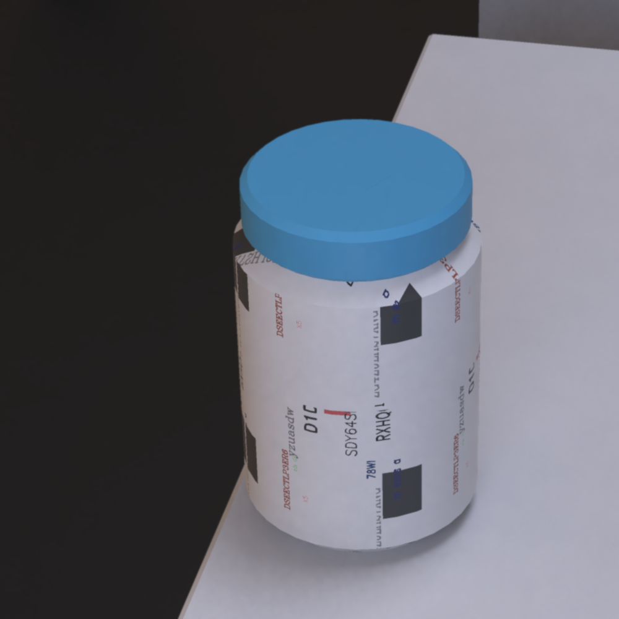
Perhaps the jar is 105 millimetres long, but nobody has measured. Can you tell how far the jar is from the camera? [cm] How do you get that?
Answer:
Real size ≈ 11.7 cm
Endpoints: (357, 119), (357, 551)
Size in the image = 551 - 119 = 432 px
Focal length ≈ 2310 px
Distance = focal length * real size / size in the image = 2310 * 11.7 / 432 = 62.6 cm
